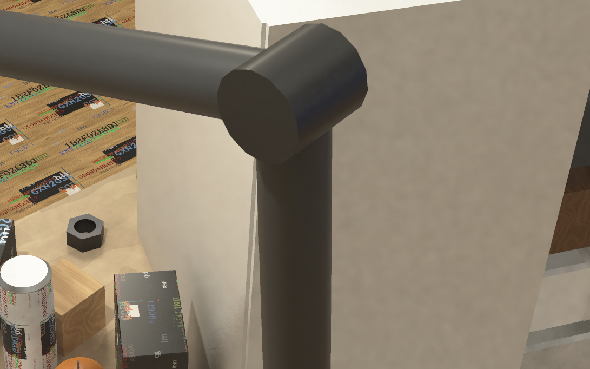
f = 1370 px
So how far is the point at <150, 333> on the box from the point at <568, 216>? 39.3 cm.
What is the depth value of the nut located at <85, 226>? 156.5 cm.
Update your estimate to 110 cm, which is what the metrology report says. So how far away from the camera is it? 110 cm.
